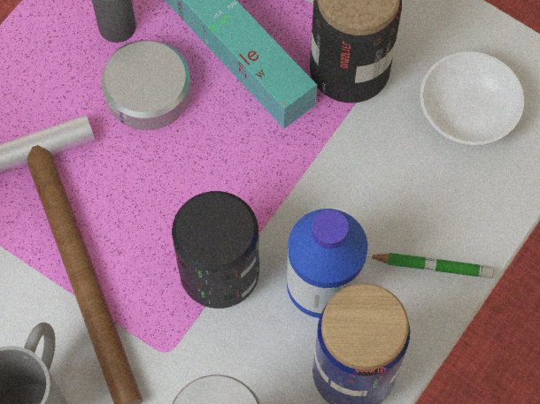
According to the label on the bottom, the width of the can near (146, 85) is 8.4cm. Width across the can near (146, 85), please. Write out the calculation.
Physical size ~ 8.4 cm (from the question)
No estimate is needed, so the answer is 8.4 cm.
